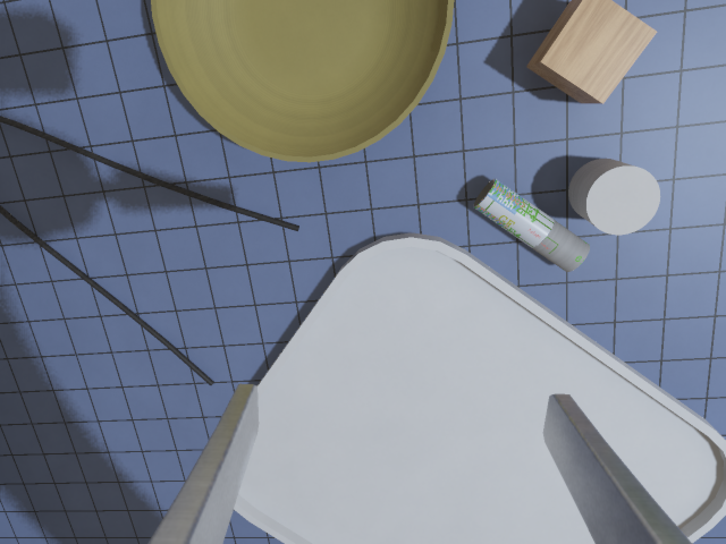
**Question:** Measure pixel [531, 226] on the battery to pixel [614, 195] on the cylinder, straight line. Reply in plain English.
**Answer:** About 4.6 cm.

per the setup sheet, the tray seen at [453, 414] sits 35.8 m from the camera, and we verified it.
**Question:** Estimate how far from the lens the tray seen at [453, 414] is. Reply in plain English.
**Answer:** It looks closer to 35.8 cm, so I'd double-check that 35.8 m.

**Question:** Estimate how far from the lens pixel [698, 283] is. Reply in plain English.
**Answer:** Roughly 31.1 cm from the viewpoint.

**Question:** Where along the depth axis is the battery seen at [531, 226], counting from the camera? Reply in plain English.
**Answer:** About 29.1 cm.

